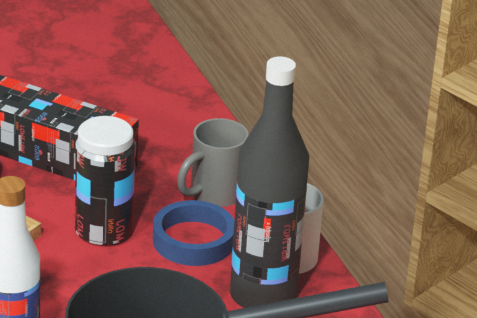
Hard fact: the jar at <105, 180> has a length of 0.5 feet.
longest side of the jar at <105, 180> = 0.5 feet
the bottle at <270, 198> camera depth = 7.5 feet
